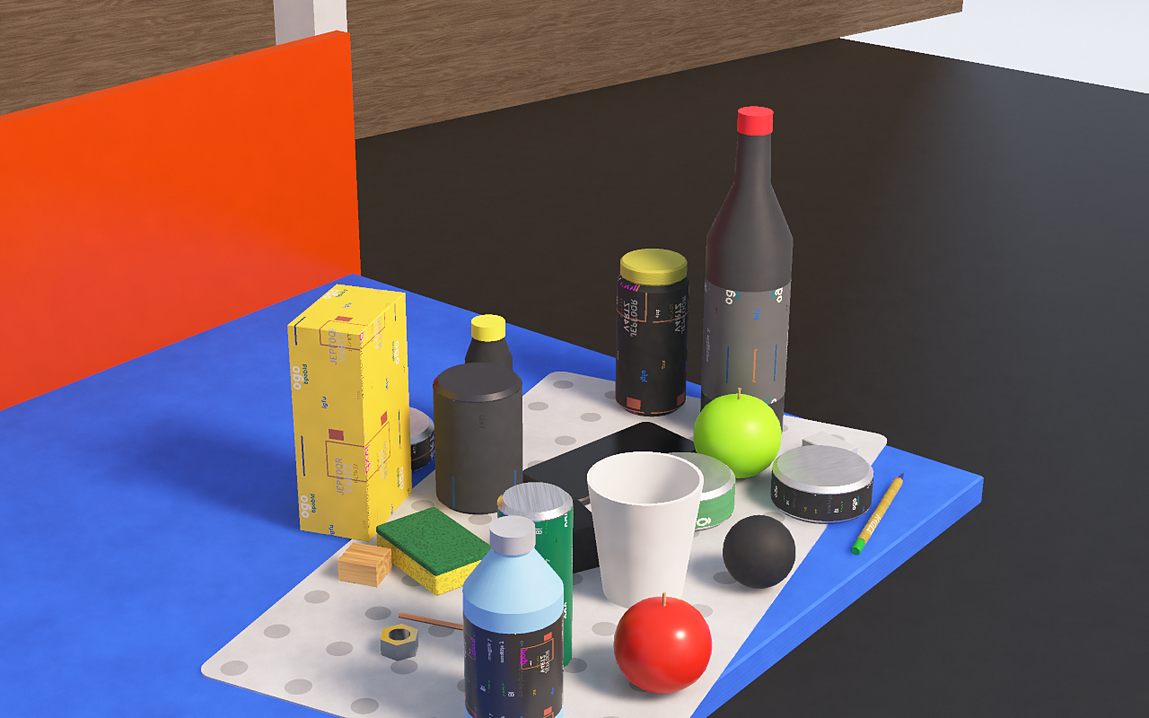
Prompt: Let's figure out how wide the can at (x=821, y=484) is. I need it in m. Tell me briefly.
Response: For the can at (x=821, y=484), the width is 0.08m.

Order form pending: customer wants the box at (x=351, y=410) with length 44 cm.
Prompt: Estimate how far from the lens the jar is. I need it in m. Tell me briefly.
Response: The camera sees the jar at a depth of 1.67m.

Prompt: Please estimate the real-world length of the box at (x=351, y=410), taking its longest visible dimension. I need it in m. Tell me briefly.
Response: Along its longest axis, the box at (x=351, y=410) measures 0.21m.

